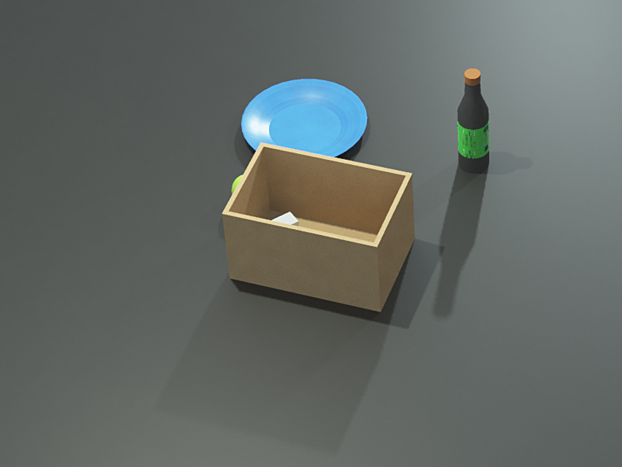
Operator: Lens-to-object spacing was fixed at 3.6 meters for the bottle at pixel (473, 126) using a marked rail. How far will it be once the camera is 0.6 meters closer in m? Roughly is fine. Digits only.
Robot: 3
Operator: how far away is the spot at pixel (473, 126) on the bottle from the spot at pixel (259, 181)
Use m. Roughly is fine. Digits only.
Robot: 0.3
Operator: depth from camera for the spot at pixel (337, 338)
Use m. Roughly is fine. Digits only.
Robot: 3.4
